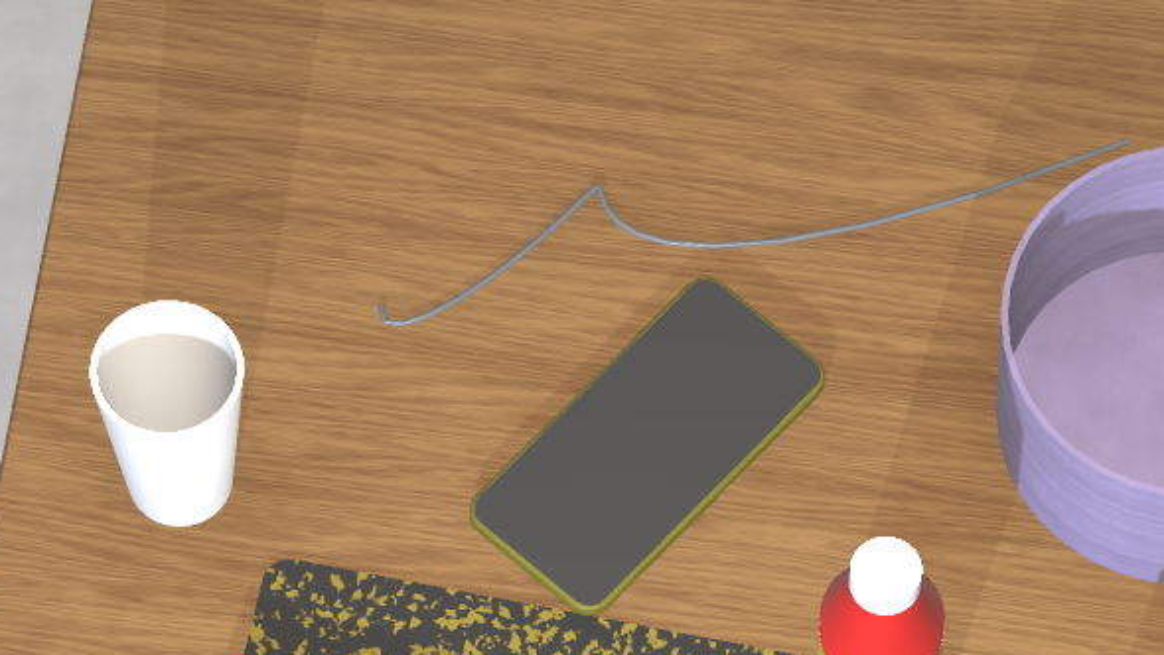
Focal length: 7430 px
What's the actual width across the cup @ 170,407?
0.06 m.
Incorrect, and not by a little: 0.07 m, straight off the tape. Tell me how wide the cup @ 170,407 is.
0.07 m.
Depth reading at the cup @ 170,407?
3.89 m.
